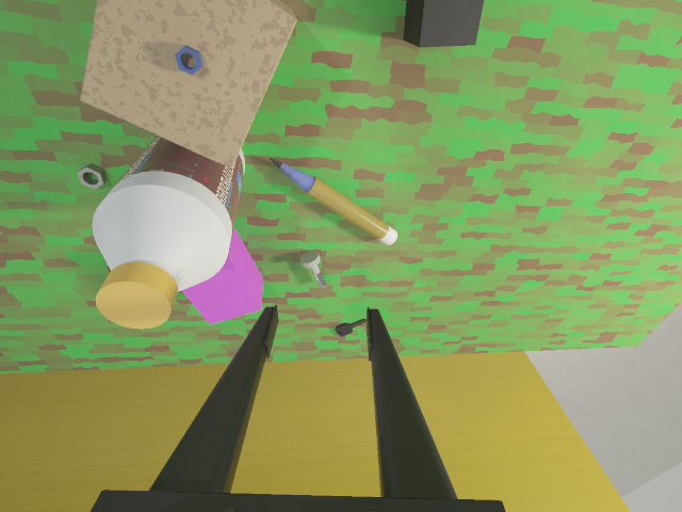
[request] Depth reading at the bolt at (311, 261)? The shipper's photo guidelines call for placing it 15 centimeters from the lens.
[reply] Approx. 33.6 centimeters.
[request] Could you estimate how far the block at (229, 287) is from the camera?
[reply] Approx. 30.6 centimeters.
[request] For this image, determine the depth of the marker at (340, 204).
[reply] Approx. 30.3 centimeters.
